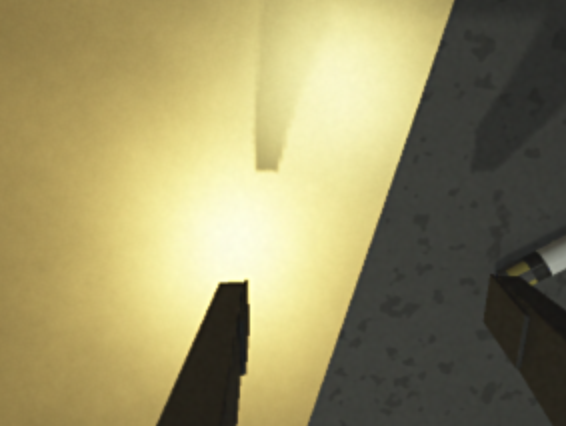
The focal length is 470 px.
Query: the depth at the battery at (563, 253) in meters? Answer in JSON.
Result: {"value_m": 0.175}
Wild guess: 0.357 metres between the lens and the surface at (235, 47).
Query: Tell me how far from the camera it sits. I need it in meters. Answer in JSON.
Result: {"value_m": 0.156}
